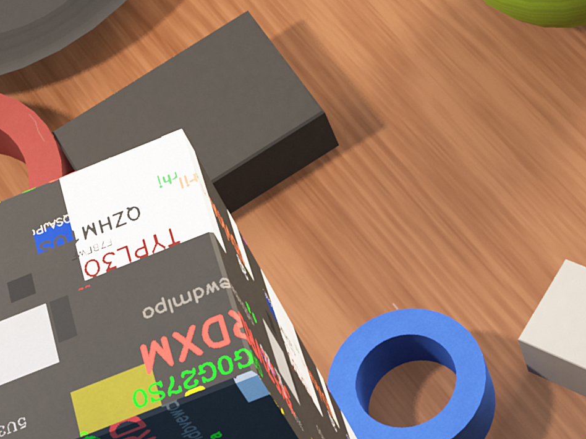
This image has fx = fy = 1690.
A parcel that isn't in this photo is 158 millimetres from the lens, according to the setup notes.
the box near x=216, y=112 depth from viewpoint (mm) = 595
